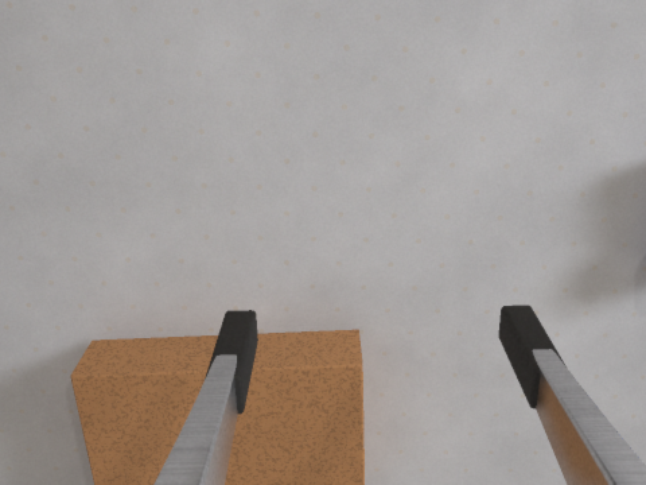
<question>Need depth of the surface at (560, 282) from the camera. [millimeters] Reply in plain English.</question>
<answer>296 mm, roughly.</answer>
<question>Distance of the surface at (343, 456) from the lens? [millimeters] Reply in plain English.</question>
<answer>Roughly 295 mm.</answer>
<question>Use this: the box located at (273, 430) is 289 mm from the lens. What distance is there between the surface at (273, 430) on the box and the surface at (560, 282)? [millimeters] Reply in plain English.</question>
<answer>Straight line: 145 mm.</answer>
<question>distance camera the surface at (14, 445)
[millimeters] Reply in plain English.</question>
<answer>328 mm from the camera.</answer>
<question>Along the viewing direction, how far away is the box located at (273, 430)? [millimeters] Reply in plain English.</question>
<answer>It's 289 mm.</answer>
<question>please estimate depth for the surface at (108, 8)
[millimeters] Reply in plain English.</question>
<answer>The depth is 251 mm.</answer>
